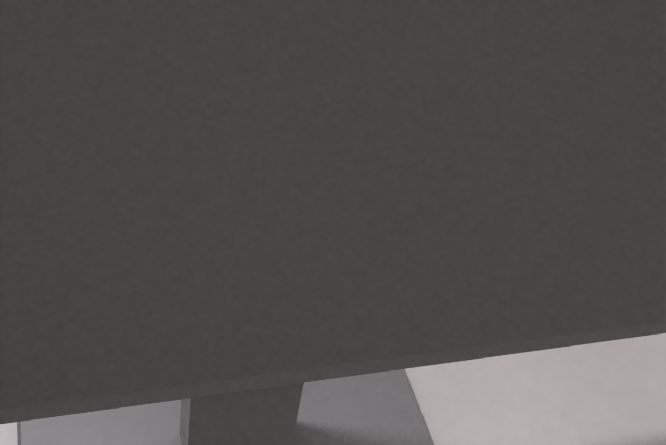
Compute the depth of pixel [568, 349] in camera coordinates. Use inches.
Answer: 23 inches
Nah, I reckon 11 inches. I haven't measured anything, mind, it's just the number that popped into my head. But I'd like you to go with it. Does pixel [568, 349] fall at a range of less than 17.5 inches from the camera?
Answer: No
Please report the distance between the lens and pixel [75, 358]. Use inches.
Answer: 14.5 inches
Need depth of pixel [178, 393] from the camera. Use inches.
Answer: 15.9 inches
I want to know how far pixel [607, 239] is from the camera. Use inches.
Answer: 16.1 inches
